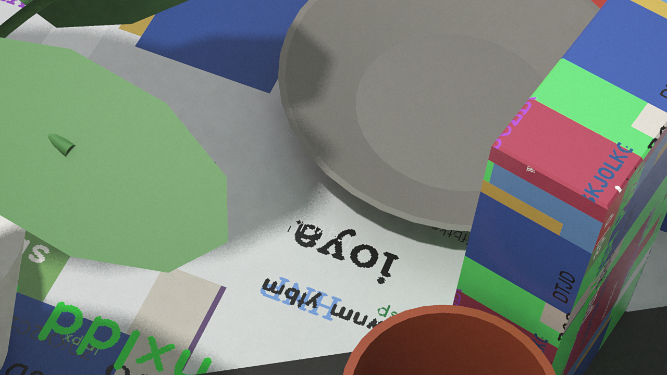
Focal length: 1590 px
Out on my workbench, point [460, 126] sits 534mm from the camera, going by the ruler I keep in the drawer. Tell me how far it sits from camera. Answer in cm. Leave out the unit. 53.4
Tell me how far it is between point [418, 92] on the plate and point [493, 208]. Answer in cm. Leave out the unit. 17.4
